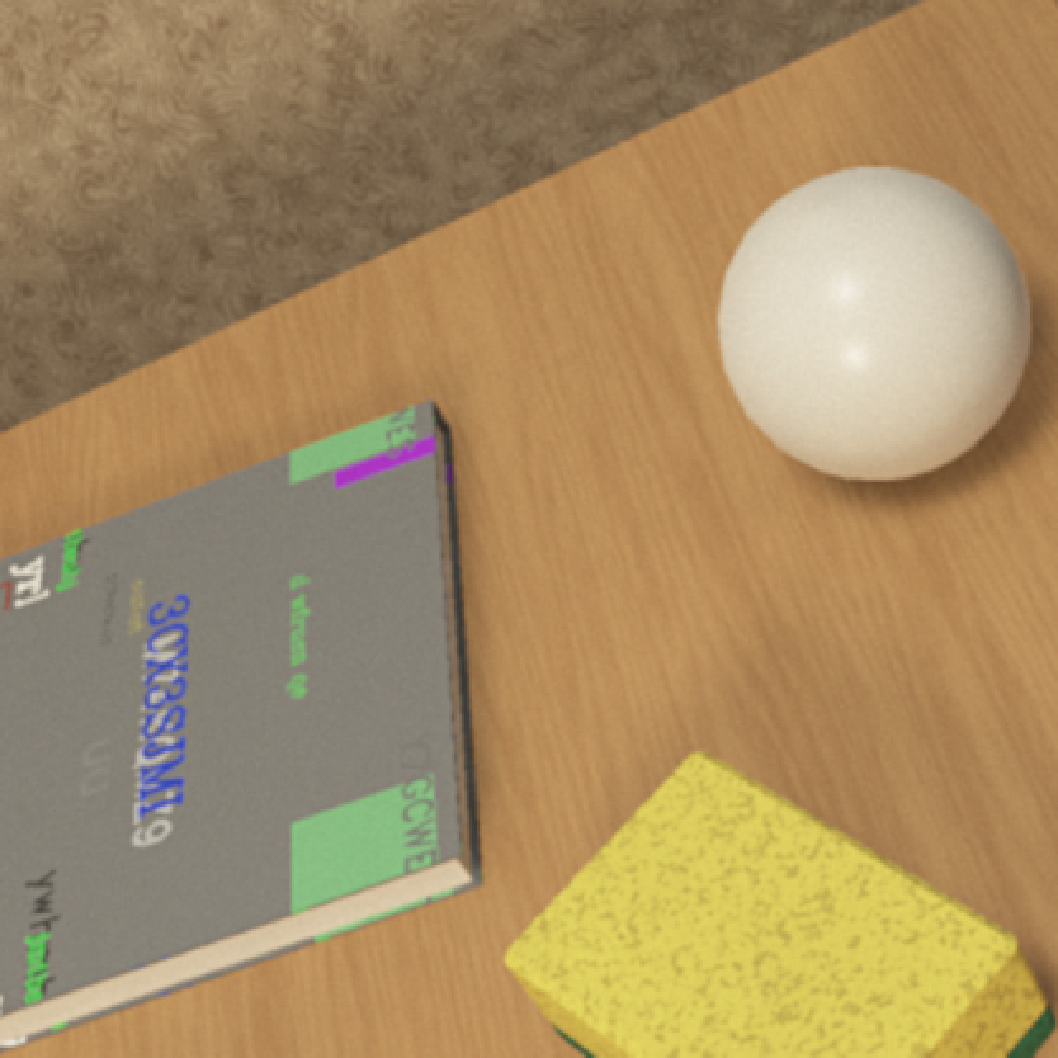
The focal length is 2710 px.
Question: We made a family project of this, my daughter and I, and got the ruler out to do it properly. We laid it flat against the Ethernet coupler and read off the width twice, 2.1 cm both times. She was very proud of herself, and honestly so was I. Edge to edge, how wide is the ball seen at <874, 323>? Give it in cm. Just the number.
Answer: 6.5

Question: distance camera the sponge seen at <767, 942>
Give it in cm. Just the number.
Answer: 48.2

